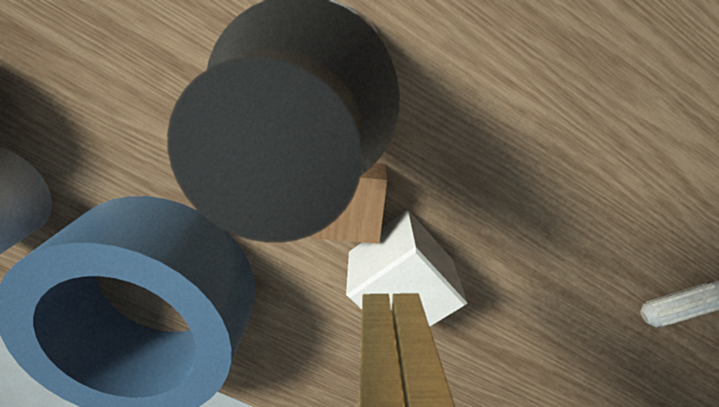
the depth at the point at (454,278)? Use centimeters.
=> 20.3
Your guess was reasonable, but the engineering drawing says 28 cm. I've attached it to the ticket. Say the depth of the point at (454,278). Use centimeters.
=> 28
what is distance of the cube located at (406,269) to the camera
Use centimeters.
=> 25.5
